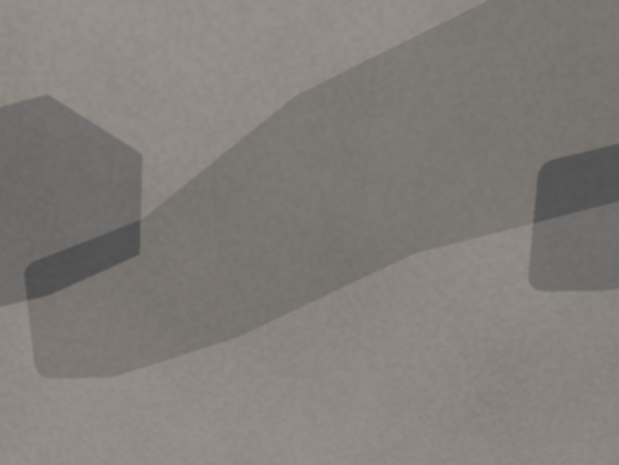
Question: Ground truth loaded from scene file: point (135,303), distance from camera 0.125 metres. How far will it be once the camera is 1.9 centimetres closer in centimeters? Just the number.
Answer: 10.6

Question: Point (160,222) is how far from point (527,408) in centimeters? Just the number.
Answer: 4.7

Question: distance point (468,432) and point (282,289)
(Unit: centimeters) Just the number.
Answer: 2.8

